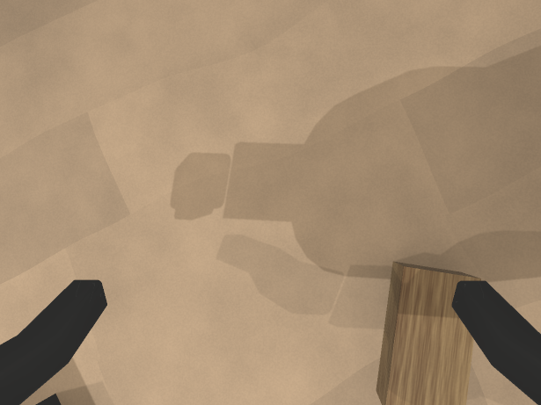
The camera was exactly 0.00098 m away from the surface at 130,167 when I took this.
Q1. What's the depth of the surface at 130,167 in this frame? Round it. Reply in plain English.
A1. About 0.15 m, going by the photo. Is 0.00098 m a typo?

